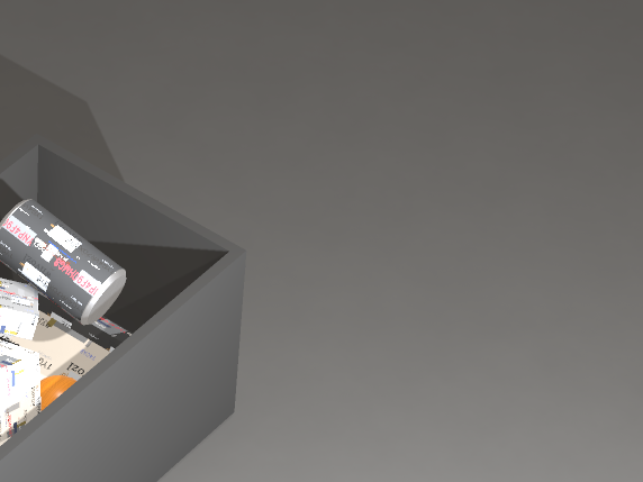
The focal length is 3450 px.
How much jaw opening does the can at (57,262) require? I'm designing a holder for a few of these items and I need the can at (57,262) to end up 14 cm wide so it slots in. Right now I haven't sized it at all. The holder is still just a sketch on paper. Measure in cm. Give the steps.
Distance from the camera ≈ 327.6 cm
Edges: (37, 288), (78, 234)
Size in pixels = sqrt((78 - 37)^2 + (288 - 234)^2) = 68 px
Actual size = distance from the camera * size in pixels / focal length = 327.6 * 68 / 3450 = 6.5 cm
